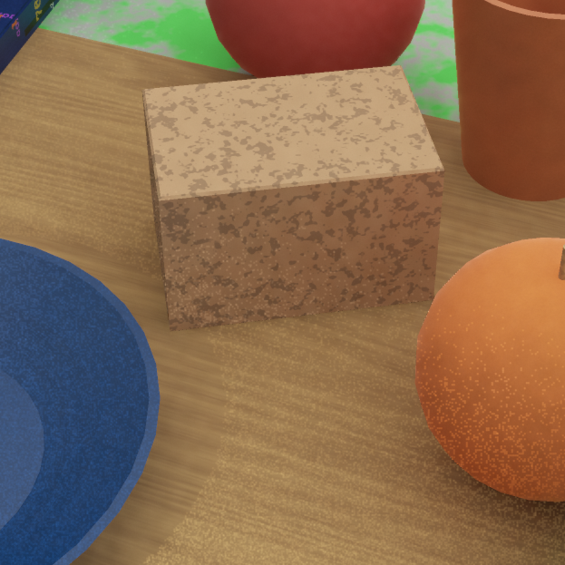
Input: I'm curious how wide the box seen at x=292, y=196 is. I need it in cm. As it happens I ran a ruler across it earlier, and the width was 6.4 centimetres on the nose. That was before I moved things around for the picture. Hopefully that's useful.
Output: 6.4 centimetres.
